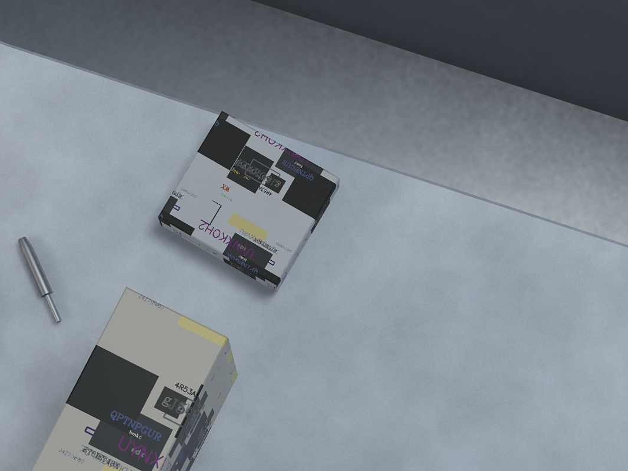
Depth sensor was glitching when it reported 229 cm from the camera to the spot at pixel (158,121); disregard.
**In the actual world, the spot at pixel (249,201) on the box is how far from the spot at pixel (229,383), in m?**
about 0.11 meters

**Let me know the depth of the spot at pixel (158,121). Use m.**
about 1.53 meters

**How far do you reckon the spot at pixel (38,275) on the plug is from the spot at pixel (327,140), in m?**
about 0.81 meters

